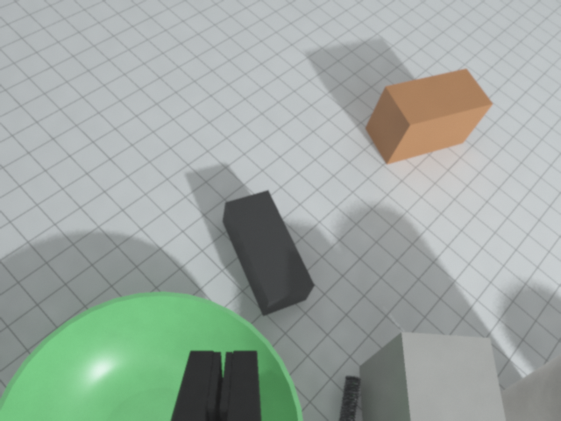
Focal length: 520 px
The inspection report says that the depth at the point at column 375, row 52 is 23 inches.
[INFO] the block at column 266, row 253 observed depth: 16 inches
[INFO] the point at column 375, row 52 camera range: 23 inches
